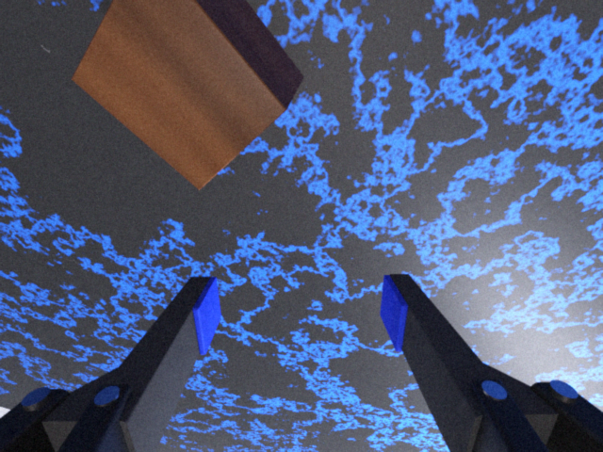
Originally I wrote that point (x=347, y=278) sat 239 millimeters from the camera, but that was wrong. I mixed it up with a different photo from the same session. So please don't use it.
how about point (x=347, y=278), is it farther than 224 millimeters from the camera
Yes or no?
no
